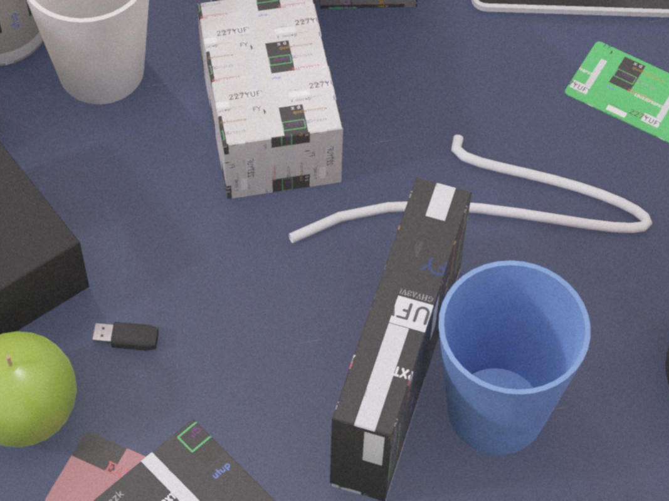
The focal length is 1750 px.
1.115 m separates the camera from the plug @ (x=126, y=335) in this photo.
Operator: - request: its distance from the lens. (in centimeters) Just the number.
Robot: 111.5
